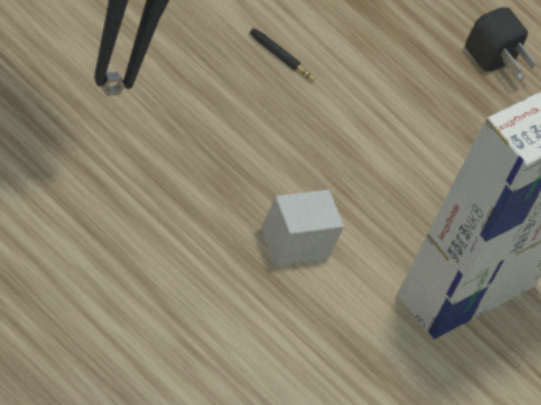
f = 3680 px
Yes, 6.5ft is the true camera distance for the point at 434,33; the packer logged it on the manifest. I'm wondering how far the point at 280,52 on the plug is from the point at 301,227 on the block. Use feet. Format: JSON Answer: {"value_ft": 0.4}
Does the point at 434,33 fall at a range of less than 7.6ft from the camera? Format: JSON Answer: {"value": true}
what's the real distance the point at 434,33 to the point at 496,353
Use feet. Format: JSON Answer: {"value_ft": 0.7}
